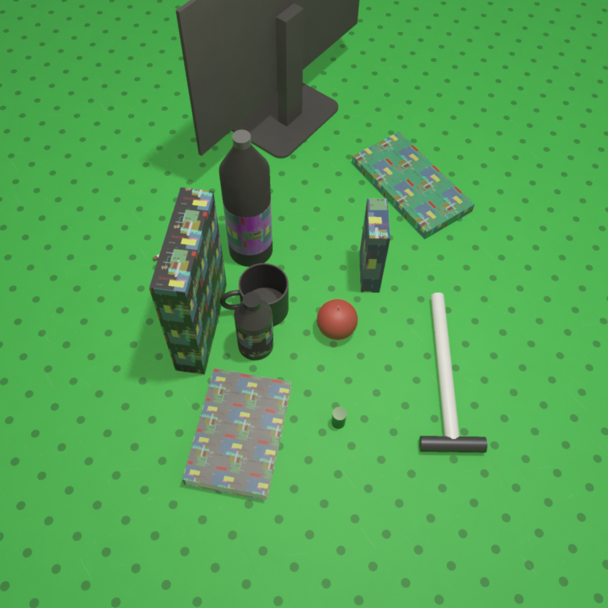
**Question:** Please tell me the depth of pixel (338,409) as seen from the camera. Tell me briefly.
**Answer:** Roughly 118.5 centimetres.

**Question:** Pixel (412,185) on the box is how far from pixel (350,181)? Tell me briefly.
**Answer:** Around 13.4 centimetres.

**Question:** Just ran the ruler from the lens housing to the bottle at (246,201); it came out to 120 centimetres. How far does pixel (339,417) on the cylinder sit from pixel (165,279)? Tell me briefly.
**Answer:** Straight line: 37.2 centimetres.

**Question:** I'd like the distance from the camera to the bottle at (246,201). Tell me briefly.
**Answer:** 120 centimetres.

